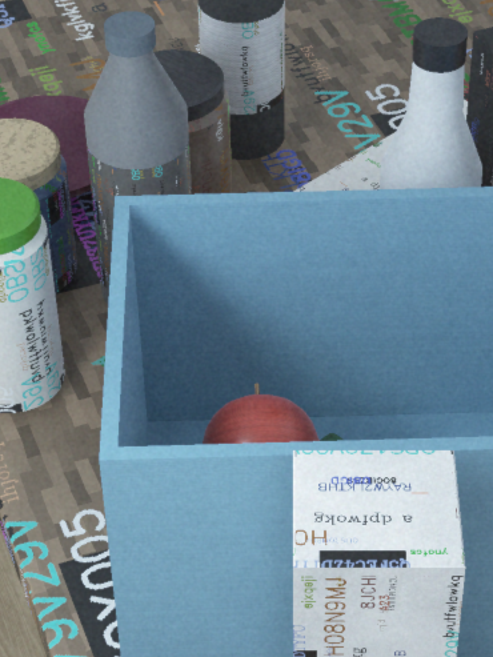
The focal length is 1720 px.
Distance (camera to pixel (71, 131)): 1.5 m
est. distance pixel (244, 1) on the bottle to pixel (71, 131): 0.213 m
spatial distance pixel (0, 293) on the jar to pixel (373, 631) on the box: 0.412 m
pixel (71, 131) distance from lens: 1.5 m
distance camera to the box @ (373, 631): 0.883 m
